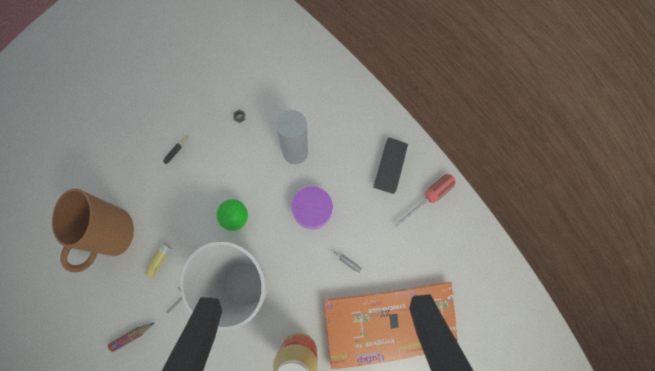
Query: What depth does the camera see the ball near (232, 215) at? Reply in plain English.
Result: In camera coordinates, the ball near (232, 215) has a depth of 36.6cm.
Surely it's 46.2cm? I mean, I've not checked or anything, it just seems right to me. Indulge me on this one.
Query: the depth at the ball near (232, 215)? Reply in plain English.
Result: The distance from the camera to the ball near (232, 215) is 36.6cm.
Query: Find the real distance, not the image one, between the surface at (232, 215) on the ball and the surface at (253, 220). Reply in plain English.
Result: The vector from the surface at (232, 215) on the ball to the surface at (253, 220) has a length of 4.3cm.
